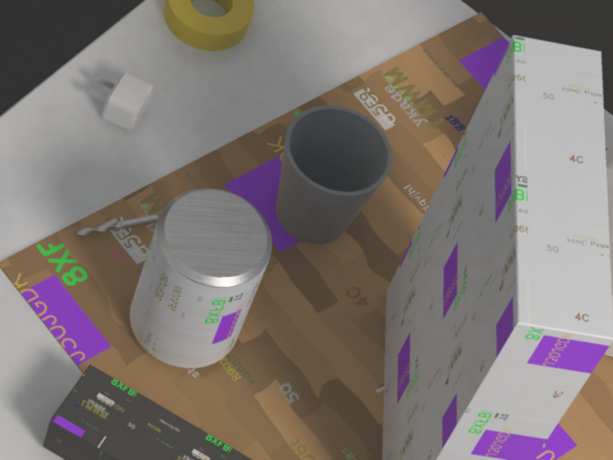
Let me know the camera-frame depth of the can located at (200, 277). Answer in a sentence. The can located at (200, 277) is at a depth of 4.5 ft.
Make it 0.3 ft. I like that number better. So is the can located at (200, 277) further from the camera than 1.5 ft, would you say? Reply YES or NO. YES.
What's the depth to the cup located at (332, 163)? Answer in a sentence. In camera coordinates, the cup located at (332, 163) has a depth of 5.1 ft.
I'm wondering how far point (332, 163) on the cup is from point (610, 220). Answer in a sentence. Measured in 3D, the distance from point (332, 163) on the cup to point (610, 220) is 0.7 ft.
